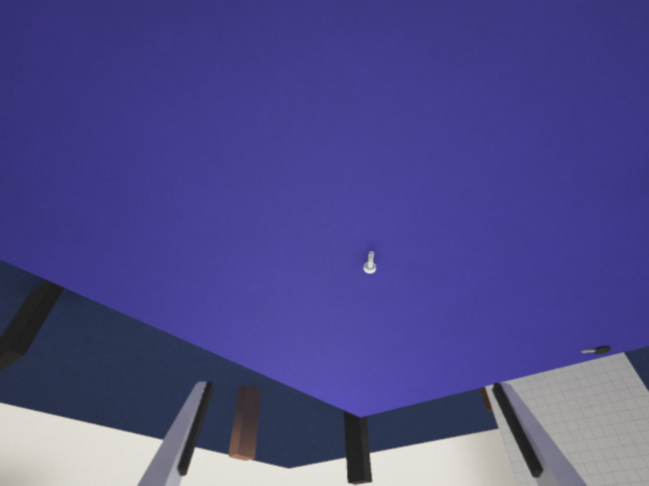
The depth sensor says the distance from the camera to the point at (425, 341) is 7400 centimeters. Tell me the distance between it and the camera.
That 7400 centimeters doesn't fit this picture. I'd estimate 48.3 centimeters.
